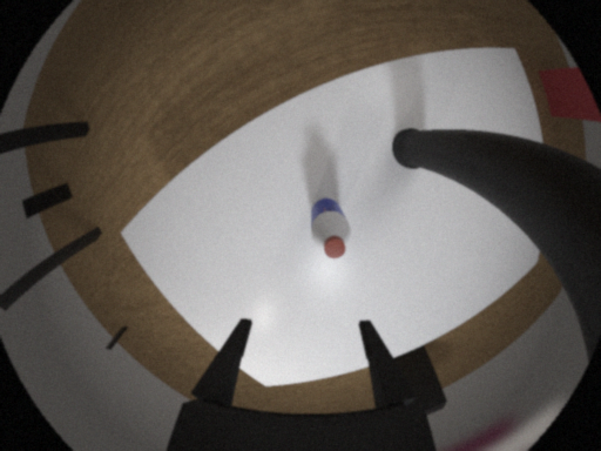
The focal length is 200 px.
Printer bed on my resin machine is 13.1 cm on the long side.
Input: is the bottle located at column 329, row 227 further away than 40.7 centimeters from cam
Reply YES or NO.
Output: NO
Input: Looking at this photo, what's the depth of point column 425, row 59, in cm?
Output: Seen from the camera, point column 425, row 59 lies at a depth of 28.1 centimeters.
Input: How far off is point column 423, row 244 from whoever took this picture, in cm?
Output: The scene depth at point column 423, row 244 is 45.1 centimeters.
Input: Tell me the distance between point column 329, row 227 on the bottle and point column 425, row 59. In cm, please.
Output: Point column 329, row 227 on the bottle and point column 425, row 59 are 46.3 centimeters apart.
